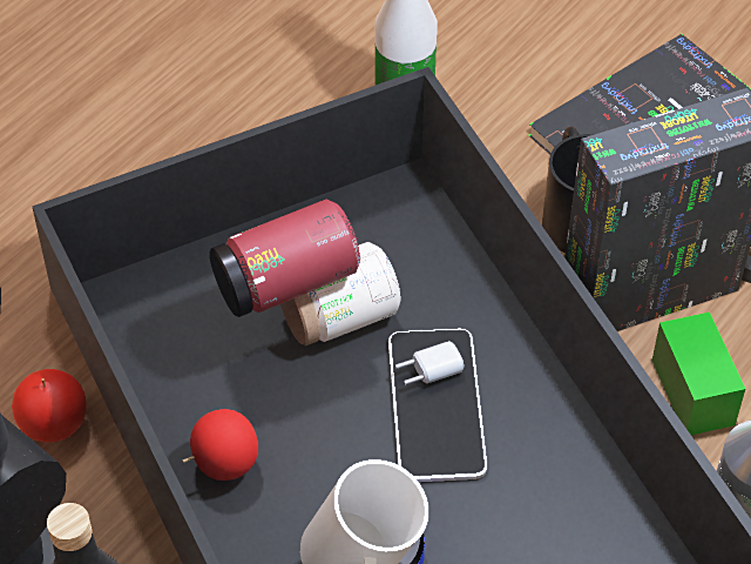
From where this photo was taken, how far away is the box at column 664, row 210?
5.1 feet
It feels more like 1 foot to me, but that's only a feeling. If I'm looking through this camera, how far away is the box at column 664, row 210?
5.1 feet
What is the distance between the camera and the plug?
5.3 feet
